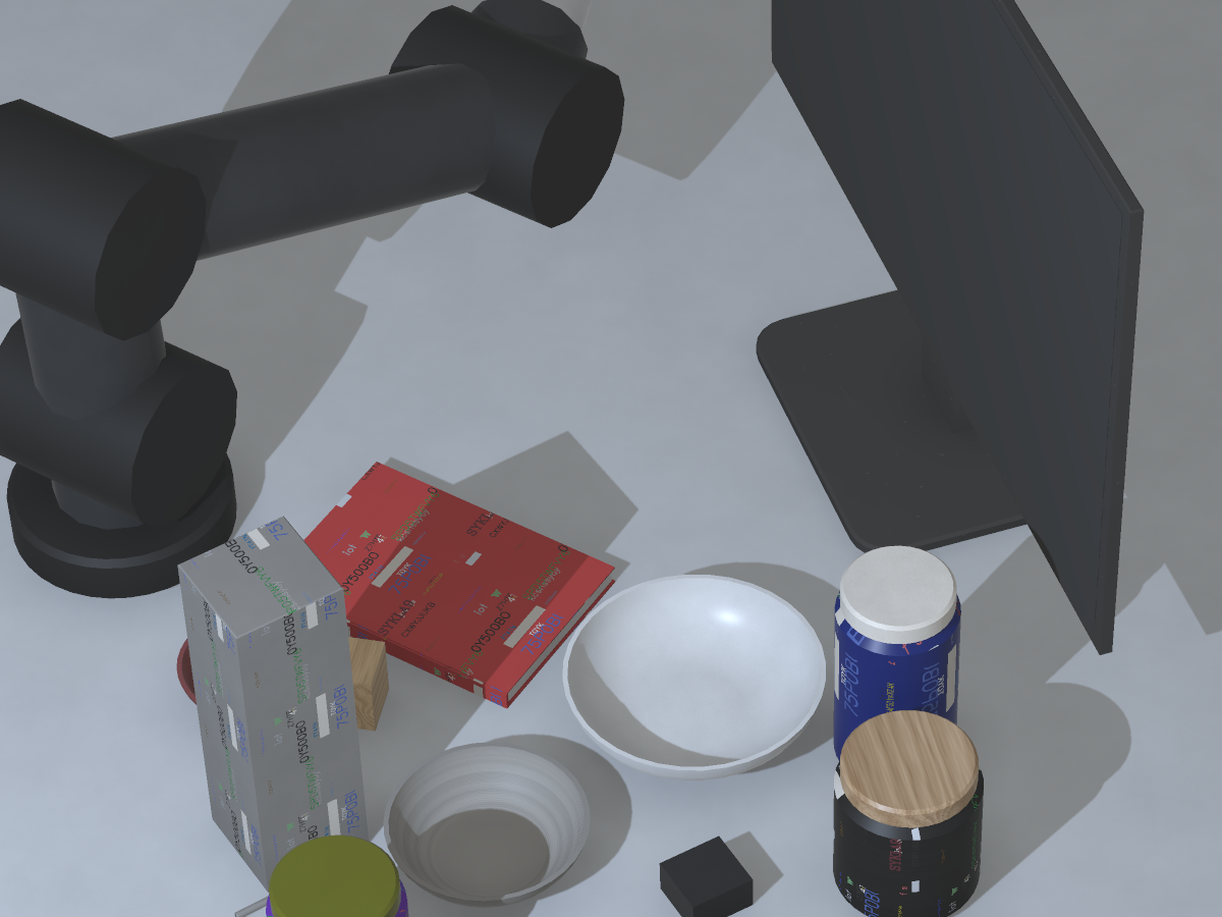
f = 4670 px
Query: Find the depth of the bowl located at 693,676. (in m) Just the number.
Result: 2.82
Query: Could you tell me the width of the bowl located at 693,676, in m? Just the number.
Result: 0.16
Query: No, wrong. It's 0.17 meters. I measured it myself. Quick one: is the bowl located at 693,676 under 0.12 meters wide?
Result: no
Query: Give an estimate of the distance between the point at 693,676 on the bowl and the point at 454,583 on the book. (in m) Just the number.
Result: 0.18
